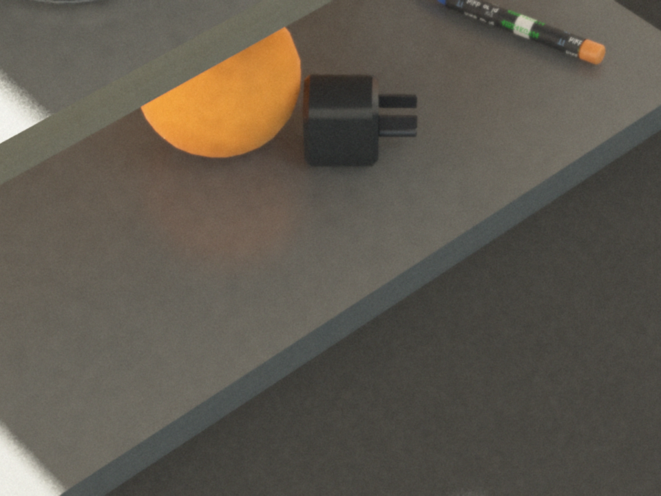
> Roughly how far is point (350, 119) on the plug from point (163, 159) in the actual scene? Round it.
About 8 centimeters
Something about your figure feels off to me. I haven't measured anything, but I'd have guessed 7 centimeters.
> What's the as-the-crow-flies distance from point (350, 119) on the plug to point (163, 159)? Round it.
About 8 centimeters
